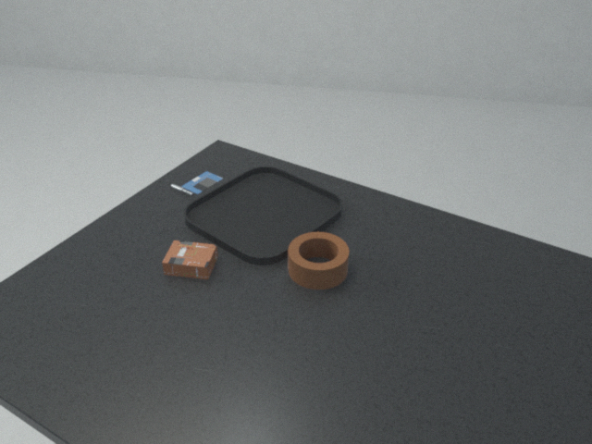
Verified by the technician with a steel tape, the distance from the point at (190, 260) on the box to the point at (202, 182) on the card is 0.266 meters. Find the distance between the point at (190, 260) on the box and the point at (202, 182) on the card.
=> 0.266 meters
